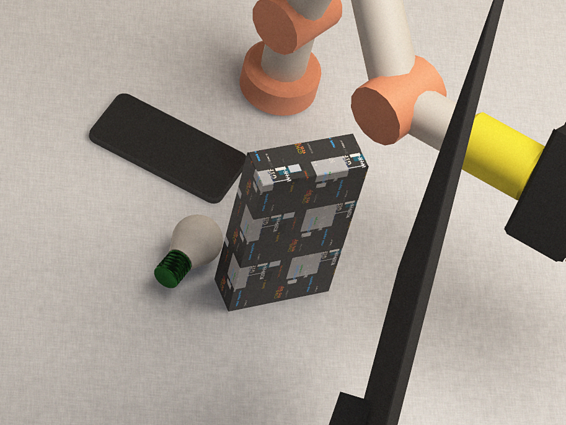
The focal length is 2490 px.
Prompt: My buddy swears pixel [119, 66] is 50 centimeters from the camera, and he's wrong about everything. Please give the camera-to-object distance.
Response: 244 centimeters

